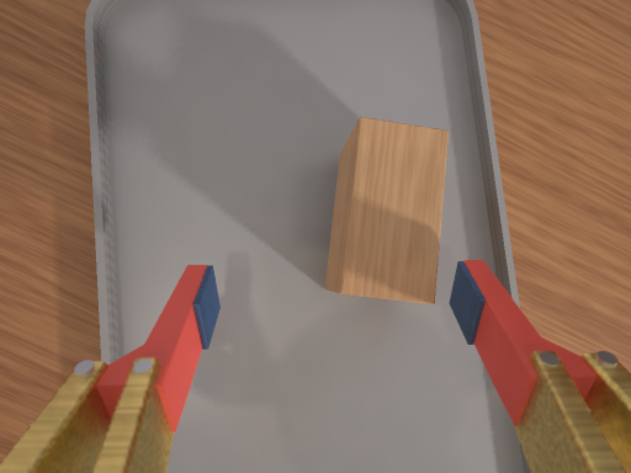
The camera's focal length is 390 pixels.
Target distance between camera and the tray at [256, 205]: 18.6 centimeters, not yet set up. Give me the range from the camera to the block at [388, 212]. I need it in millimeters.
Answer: 154 mm.
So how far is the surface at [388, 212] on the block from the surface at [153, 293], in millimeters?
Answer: 117 mm.
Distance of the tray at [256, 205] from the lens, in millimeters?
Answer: 198 mm.
